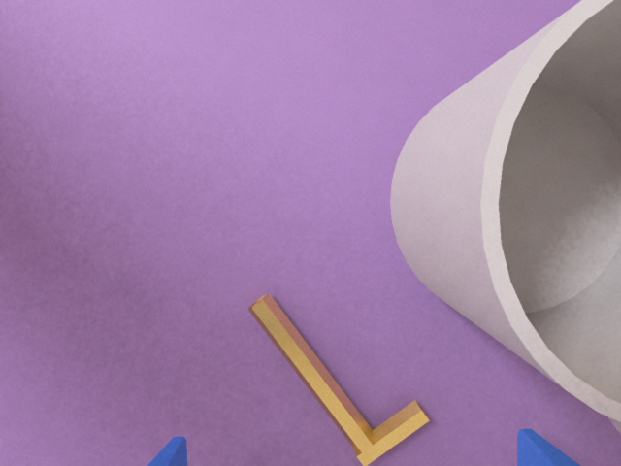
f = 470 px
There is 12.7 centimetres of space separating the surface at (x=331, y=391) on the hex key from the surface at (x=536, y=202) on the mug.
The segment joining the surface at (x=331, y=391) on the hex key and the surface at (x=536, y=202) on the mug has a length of 12.7 centimetres.
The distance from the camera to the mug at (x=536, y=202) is 21.3 centimetres.
